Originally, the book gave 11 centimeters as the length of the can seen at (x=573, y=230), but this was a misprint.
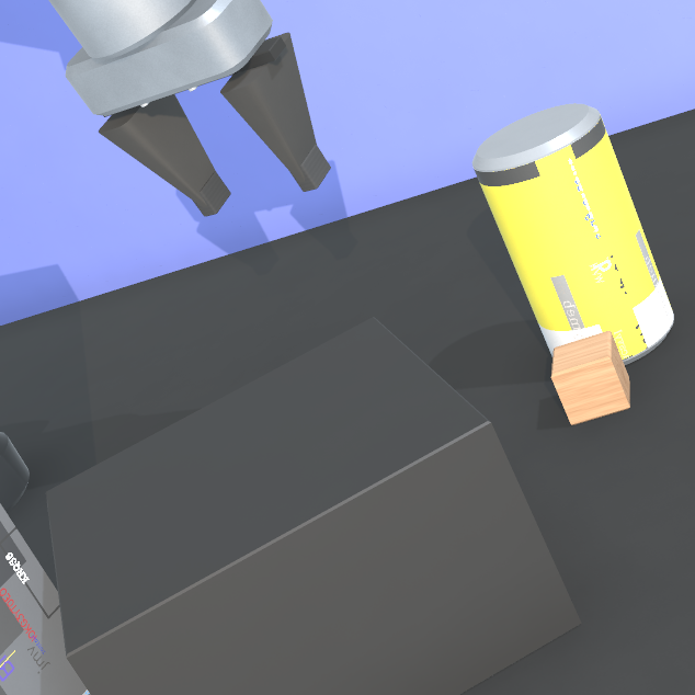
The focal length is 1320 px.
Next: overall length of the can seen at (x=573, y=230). ~13 centimeters
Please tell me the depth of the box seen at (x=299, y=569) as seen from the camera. ~45 centimeters
